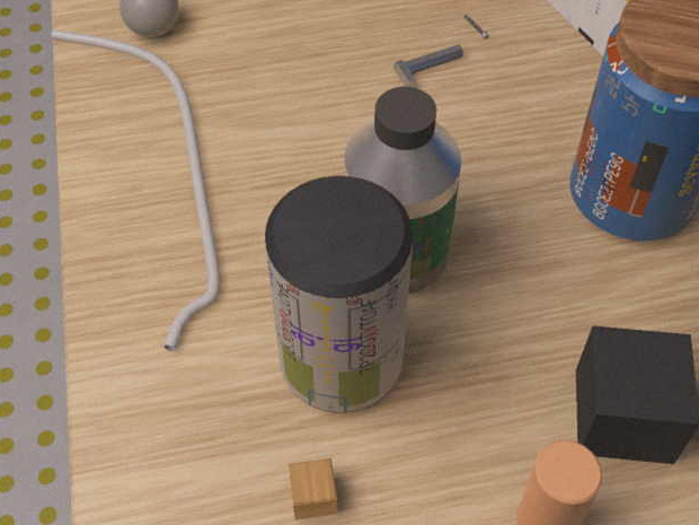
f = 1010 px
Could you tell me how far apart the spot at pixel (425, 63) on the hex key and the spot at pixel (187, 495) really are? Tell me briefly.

Approximately 31.8cm.

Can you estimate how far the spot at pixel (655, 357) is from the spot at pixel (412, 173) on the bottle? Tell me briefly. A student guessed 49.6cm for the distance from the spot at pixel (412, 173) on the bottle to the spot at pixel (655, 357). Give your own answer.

Straight line: 14.8cm.

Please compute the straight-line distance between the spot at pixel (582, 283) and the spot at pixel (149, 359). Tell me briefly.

Approximately 24.5cm.

